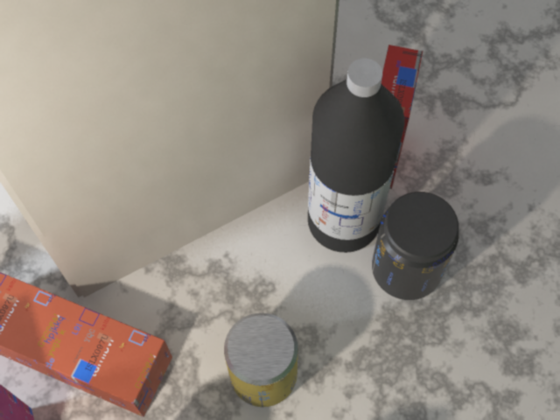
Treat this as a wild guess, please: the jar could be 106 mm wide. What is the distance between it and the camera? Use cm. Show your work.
Real span: about 7.9 cm
Edge pixels: (378, 233), (451, 258)
Apparent span = sqrt((451 - 378)^2 + (258 - 233)^2) = 77 px
Focal length: about 870 px
Distance from the camera = focal length * real span / apparent span = 870 * 7.9 / 77 = 89.3 cm
